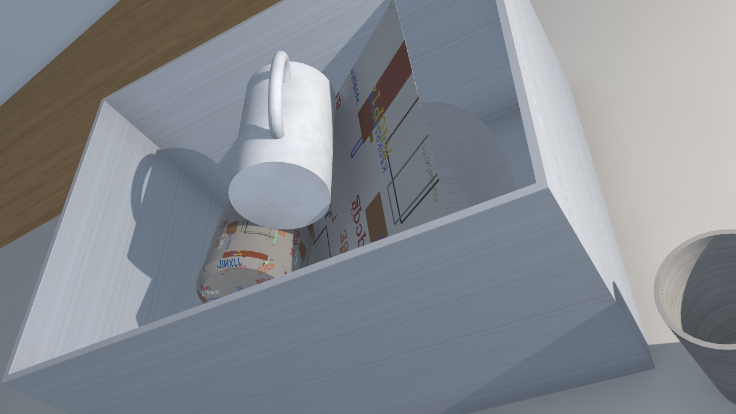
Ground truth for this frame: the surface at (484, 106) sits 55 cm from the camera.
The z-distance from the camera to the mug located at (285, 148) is 40.1 cm.
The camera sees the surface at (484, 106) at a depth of 55 cm.
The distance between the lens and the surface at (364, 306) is 33.3 cm.
